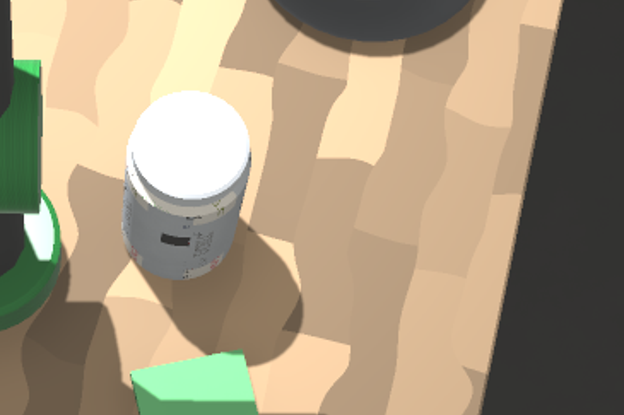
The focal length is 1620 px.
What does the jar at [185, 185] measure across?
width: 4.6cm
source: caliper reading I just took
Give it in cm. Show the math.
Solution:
Real size = 4.6 cm, as given
There's nothing to calculate: the width is 4.6 cm.
